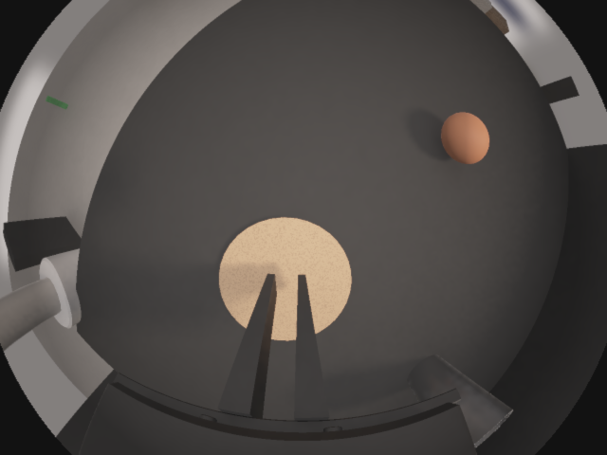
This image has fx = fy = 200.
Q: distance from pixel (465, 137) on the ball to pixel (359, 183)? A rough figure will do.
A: Straight line: 9 cm.
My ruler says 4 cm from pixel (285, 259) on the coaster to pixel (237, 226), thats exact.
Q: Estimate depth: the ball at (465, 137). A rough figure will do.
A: 11 cm from the camera.
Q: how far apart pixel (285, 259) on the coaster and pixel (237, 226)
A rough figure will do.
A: 4 cm, going by the figure you gave.
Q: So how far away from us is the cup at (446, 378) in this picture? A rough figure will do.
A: That's 12 cm.
